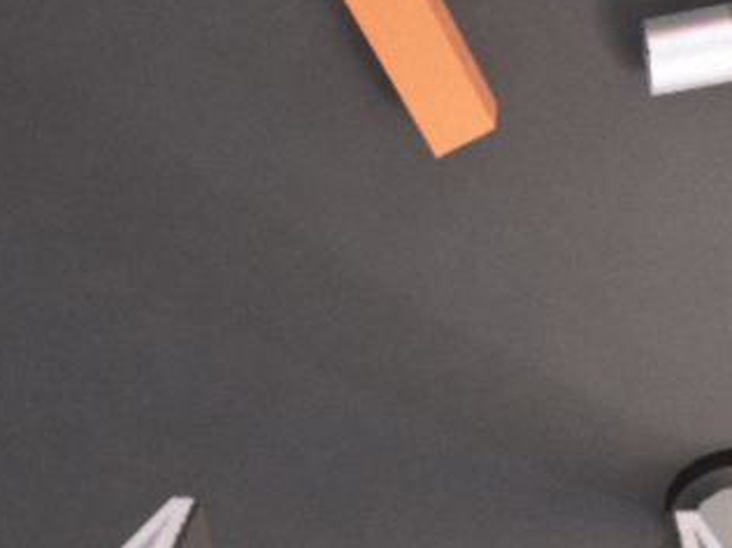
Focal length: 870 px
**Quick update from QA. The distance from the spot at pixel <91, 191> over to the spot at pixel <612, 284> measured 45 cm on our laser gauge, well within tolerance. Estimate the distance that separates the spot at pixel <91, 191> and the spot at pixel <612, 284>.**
45 cm.

